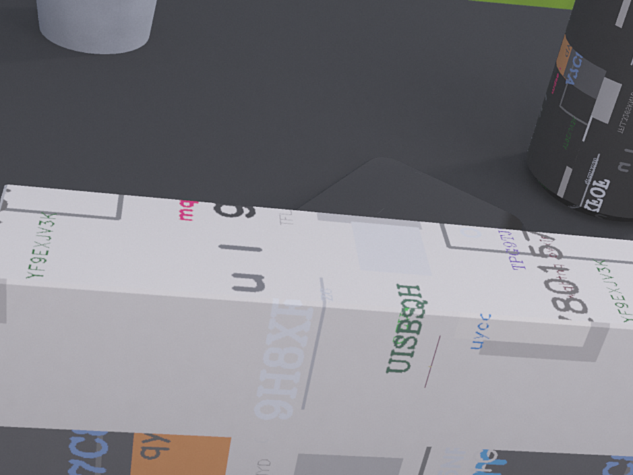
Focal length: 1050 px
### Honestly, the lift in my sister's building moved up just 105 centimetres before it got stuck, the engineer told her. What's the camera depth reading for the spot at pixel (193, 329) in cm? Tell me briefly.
The depth is 23.1 centimetres.

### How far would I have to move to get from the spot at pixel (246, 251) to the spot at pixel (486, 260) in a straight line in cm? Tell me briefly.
The distance is about 5.9 centimetres.

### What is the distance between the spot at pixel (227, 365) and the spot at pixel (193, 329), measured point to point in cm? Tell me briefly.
Looks like 1.3 centimetres.

